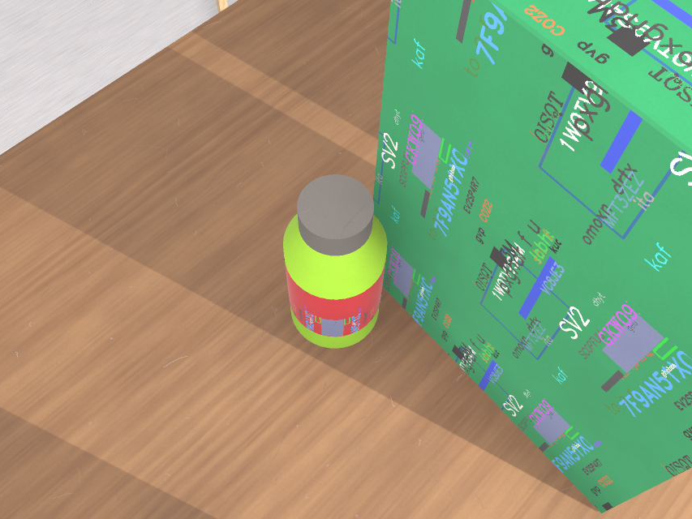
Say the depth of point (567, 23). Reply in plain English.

Around 17.8 centimeters.

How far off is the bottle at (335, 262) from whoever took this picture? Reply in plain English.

Depth: 28.6 centimeters.

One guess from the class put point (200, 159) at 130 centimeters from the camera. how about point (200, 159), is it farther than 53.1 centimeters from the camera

Nope.

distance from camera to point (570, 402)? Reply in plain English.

27.6 centimeters from the camera.

